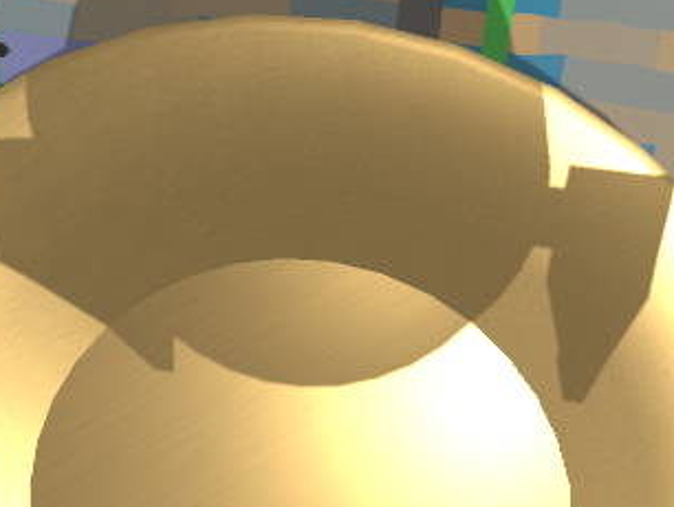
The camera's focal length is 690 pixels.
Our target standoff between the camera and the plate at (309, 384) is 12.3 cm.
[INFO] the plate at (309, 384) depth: 16.1 cm
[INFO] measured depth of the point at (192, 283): 16.2 cm
